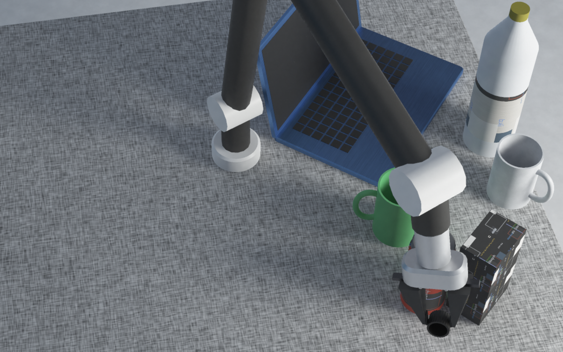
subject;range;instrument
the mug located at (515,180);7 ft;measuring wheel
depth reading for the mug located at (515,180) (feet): 7
